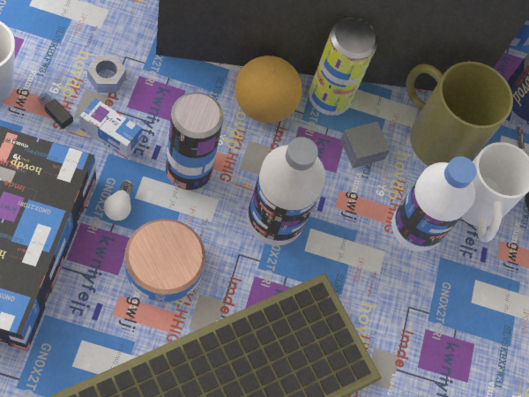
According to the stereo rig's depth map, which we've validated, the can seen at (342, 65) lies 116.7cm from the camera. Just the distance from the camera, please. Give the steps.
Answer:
Distance = 116.7 cm (as stated)
There's nothing to calculate: the depth is 116.7 cm.
